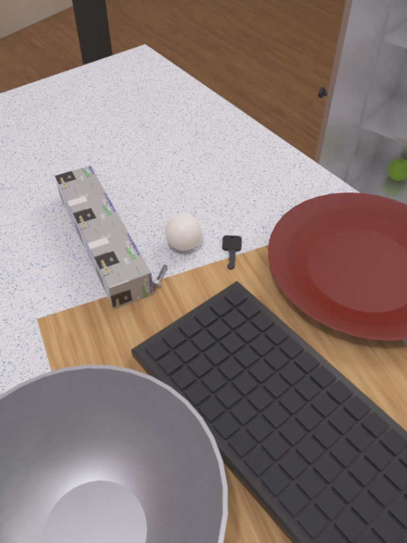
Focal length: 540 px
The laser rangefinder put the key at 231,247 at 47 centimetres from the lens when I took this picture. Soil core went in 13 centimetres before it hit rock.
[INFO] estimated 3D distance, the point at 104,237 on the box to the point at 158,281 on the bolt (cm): 5.7
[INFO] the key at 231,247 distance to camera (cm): 47
